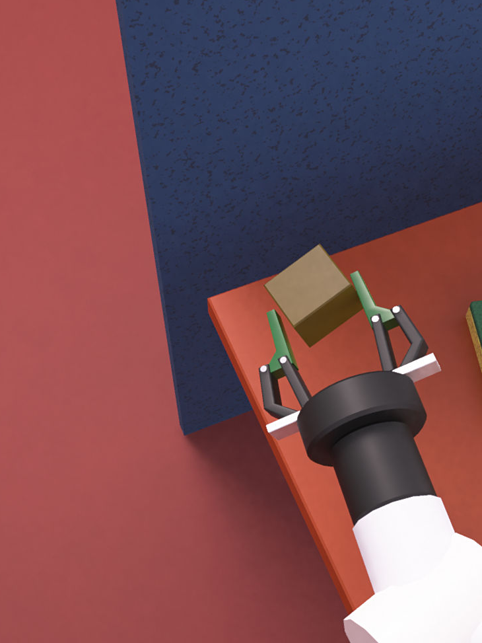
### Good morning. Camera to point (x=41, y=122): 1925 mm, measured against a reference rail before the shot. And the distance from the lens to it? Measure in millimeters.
1925 mm.

